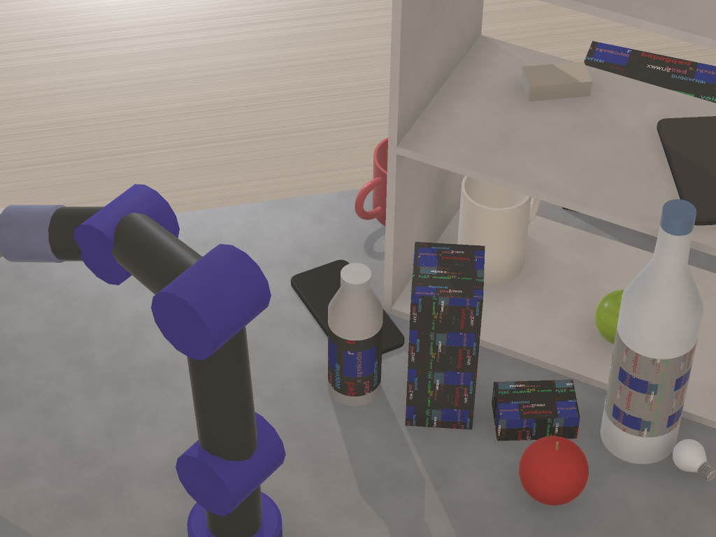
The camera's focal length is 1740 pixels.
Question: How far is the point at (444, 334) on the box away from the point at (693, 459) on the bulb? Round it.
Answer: It's about 0.3 m.

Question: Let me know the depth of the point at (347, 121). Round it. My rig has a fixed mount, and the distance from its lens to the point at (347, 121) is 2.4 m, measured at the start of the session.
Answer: From what you told me, 2.4 m.

